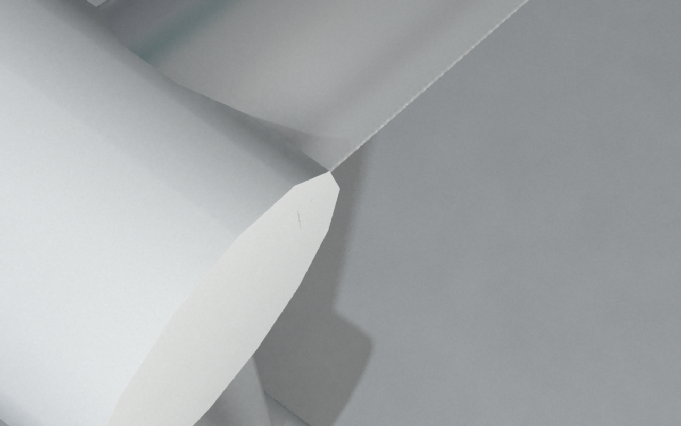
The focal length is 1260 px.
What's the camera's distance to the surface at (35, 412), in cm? 27.6 centimetres
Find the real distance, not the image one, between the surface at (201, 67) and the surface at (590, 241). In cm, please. 71.4 centimetres
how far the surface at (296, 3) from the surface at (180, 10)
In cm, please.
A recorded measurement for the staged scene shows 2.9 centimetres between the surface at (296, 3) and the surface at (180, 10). 2.9 centimetres
